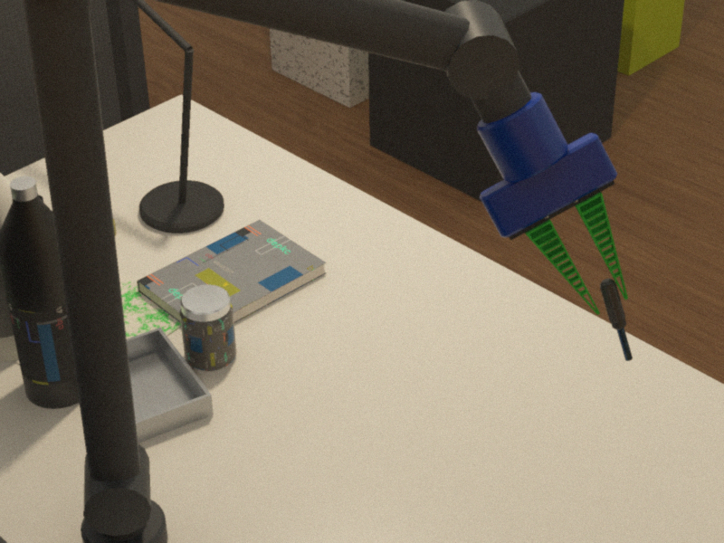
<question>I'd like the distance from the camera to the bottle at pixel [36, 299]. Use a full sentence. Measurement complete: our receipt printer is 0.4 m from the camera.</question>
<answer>The range from the camera to the bottle at pixel [36, 299] is 1.7 m.</answer>
